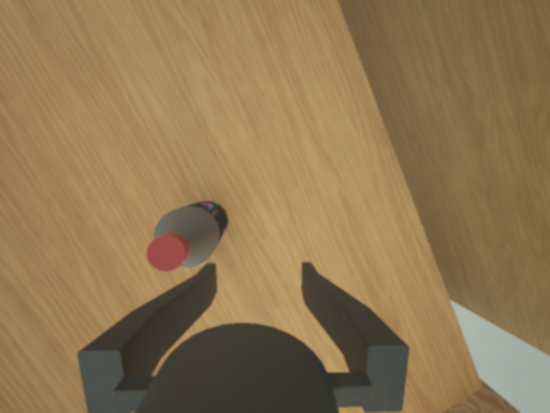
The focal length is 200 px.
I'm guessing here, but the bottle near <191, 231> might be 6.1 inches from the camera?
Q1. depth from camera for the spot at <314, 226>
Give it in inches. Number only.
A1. 14.1

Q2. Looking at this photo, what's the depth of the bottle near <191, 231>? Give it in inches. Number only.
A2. 7.6

